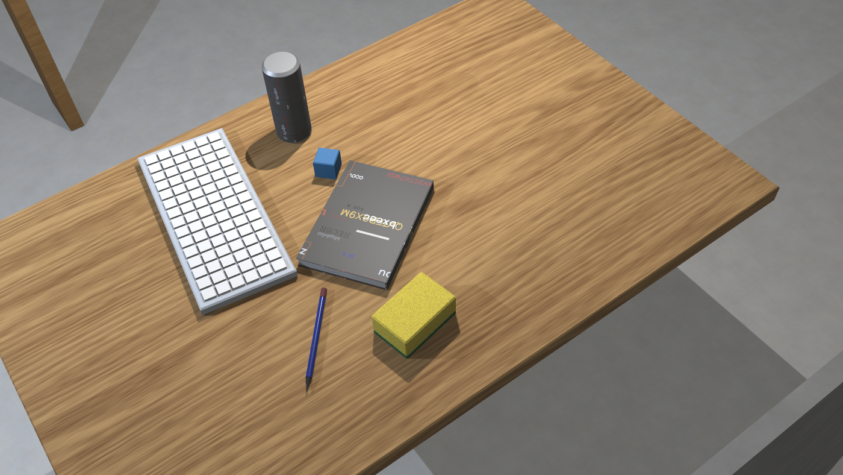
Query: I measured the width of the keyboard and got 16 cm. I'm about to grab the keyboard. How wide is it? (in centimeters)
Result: 16 cm.
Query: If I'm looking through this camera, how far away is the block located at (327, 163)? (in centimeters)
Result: 147.5 cm.
